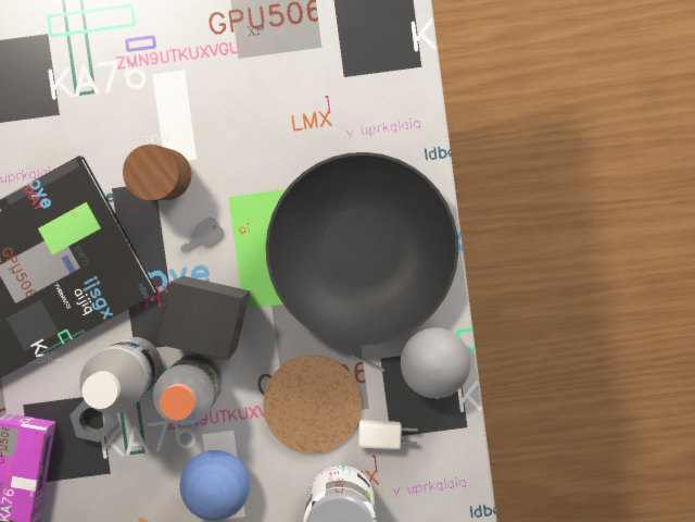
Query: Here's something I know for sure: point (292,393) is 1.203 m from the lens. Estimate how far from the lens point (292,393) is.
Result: 1.203 m
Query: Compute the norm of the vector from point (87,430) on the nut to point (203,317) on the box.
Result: ~0.189 m
